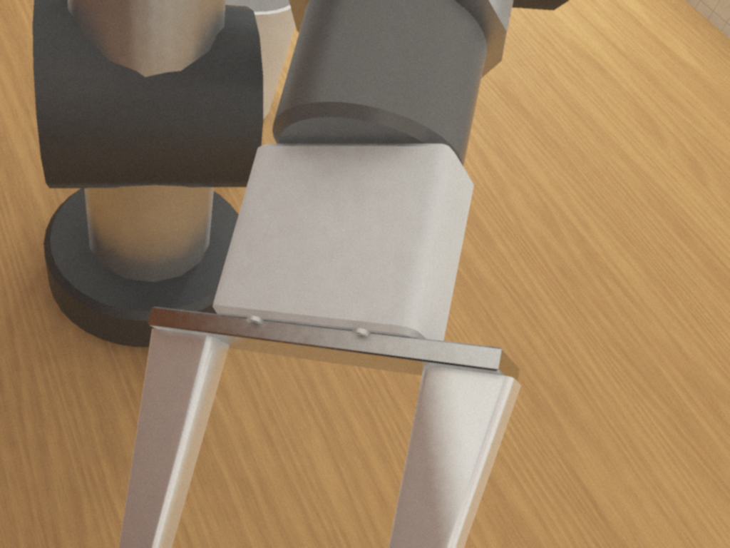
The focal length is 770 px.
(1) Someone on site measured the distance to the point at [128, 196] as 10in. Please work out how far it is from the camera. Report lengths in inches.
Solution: It's 10in away.
